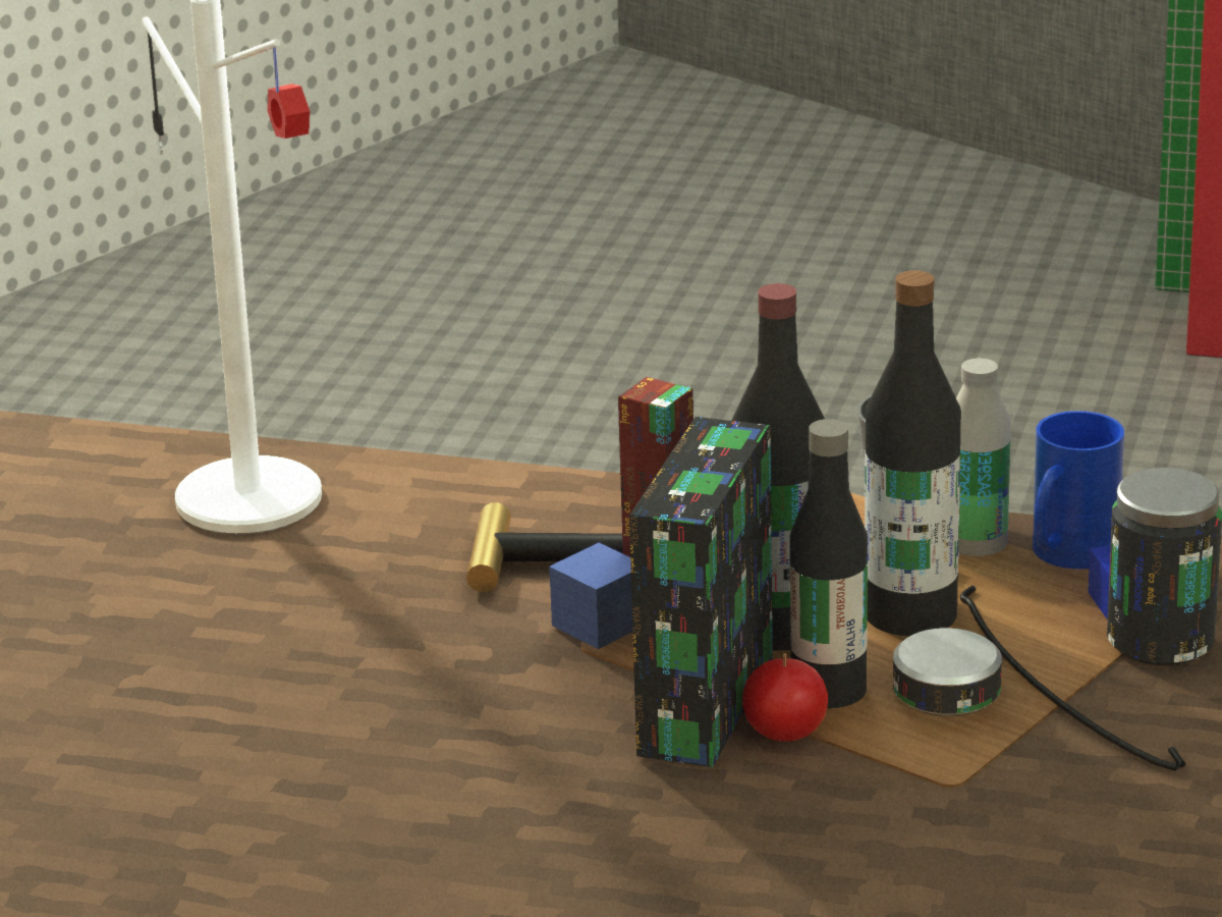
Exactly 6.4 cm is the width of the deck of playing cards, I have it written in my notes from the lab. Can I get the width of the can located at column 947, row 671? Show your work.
Distance ≈ 267.3 cm
Edge pixels: (893, 672), (1001, 672)
Span in the image = 1001 - 893 = 108 px
Focal length ≈ 3430 px
Physical span = distance × span in the image / focal length = 267.3 × 108 / 3430 = 8.4 cm
